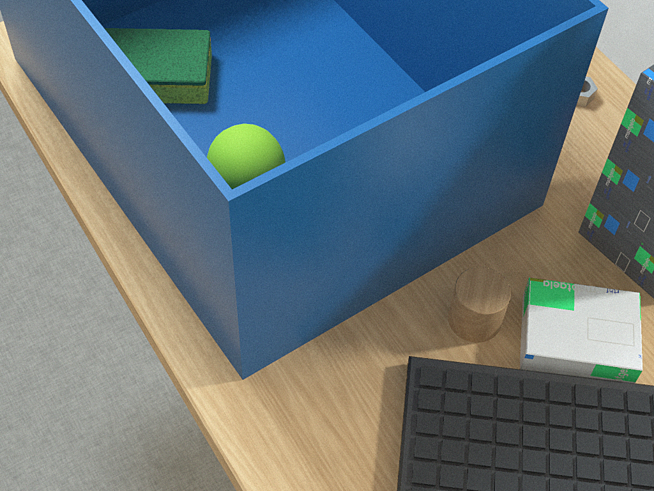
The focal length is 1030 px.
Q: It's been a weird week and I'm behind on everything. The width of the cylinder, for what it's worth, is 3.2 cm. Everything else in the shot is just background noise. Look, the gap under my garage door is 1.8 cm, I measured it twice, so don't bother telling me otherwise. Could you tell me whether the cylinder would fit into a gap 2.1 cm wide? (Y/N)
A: N
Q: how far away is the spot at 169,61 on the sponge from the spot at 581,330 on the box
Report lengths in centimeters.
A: 33.6 cm
